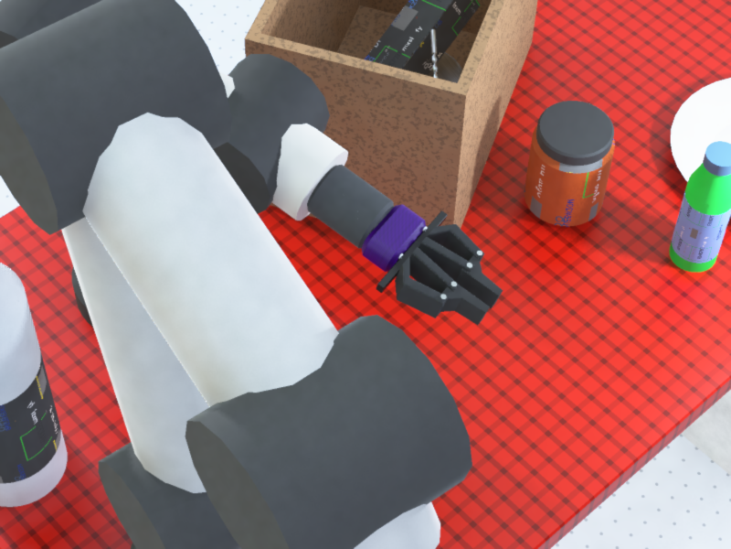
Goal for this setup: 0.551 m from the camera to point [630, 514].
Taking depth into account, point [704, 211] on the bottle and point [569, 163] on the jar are 0.129 m apart.
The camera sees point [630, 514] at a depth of 2.372 m.
